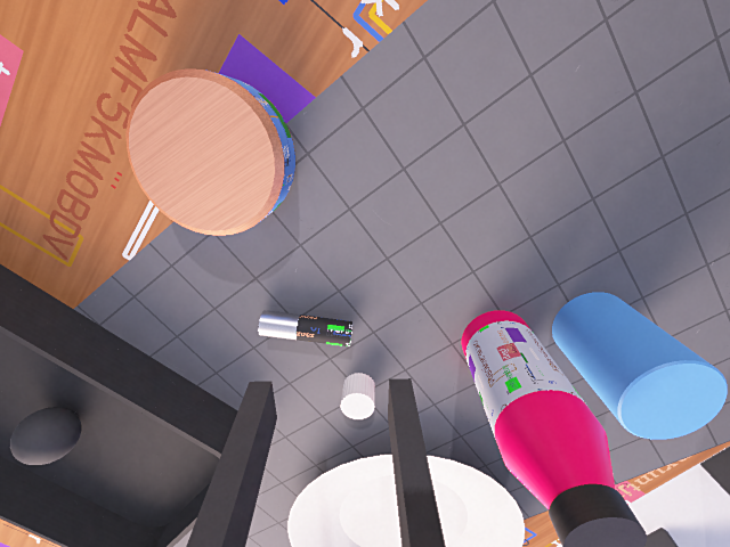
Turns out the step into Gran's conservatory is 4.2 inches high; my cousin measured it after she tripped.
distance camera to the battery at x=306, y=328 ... 9.6 inches
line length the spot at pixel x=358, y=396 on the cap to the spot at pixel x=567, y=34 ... 10 inches
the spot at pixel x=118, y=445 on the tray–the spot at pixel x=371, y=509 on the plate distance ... 9.5 inches
